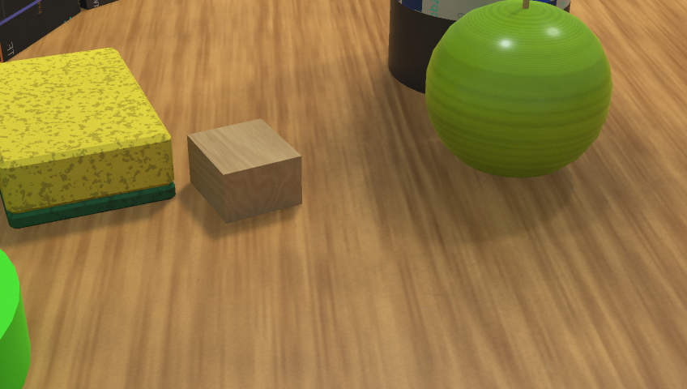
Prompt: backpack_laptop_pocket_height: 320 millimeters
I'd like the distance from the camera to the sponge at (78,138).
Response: It's 393 millimeters away.

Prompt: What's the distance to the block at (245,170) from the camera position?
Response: It's 388 millimeters away.

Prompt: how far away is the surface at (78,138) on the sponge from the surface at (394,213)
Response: I get 124 millimeters.

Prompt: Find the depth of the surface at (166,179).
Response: Estimated at 405 millimeters.

